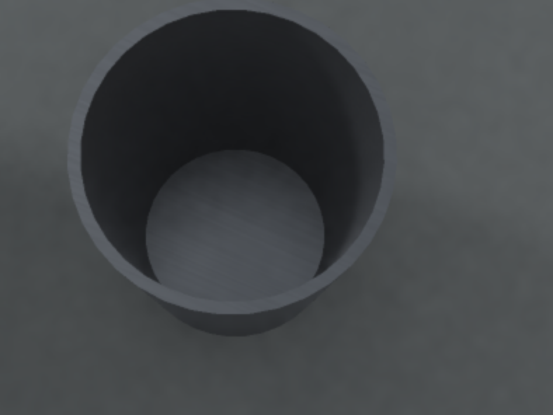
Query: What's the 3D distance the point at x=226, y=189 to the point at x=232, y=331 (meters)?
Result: Roughly 0.046 m.
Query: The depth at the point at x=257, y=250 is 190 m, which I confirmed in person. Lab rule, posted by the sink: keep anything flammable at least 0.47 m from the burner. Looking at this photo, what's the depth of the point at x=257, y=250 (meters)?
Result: Roughly 0.598 m. The 190 m figure must have the wrong number or unit.
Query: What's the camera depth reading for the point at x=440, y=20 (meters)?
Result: Maybe 0.619 m.
